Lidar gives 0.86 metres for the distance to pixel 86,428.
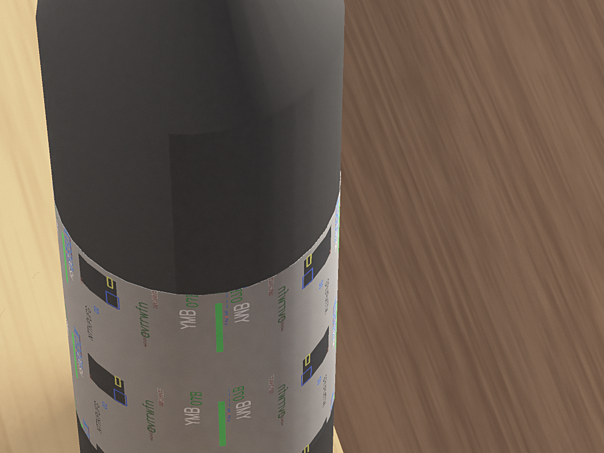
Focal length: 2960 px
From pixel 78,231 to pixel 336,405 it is 0.994 metres.
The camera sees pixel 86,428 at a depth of 0.86 metres.
